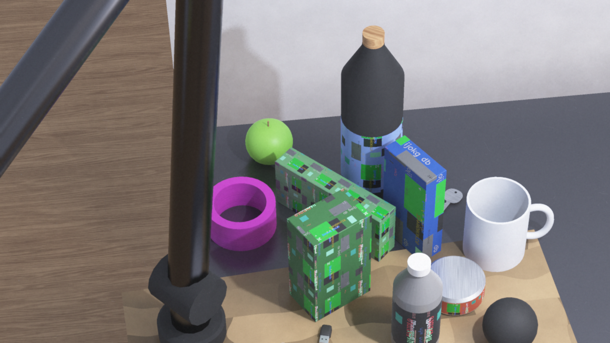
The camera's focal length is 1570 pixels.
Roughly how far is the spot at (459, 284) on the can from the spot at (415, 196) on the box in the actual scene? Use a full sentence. A string stretched from the spot at (459, 284) on the can to the spot at (415, 196) on the box would measure 14 cm.
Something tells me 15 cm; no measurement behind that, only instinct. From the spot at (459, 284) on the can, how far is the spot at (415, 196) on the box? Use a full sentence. The distance from the spot at (459, 284) on the can to the spot at (415, 196) on the box is 14 cm.
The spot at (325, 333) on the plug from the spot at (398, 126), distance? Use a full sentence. Measured in 3D, the distance from the spot at (325, 333) on the plug to the spot at (398, 126) is 31 cm.
